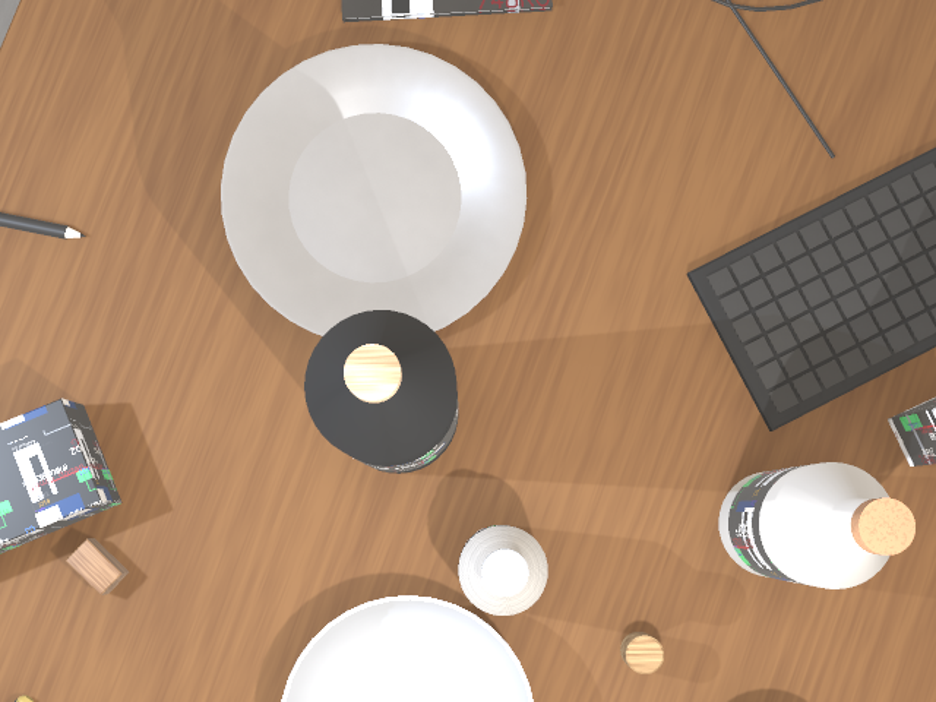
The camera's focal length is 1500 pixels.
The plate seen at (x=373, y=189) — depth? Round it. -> Close to 111 cm.
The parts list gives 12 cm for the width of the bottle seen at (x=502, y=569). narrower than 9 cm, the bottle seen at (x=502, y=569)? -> no
